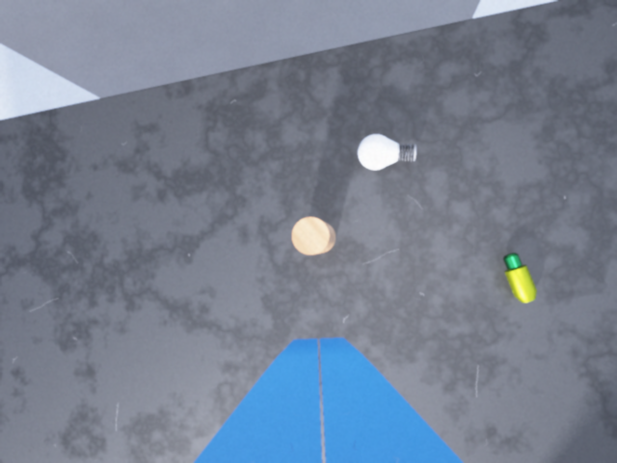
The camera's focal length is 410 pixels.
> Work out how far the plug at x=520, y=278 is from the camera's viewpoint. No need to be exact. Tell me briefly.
37 centimeters from the camera.
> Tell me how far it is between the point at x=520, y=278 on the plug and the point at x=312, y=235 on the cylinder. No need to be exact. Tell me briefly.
About 19 centimeters, straight-line.
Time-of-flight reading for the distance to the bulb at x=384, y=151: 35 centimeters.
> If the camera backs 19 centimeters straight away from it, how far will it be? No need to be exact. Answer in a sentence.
That comes to 54 centimeters.
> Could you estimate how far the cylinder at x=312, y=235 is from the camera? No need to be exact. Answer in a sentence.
That's 32 centimeters.
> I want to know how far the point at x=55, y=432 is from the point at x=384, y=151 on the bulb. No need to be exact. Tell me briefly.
Straight line: 43 centimeters.
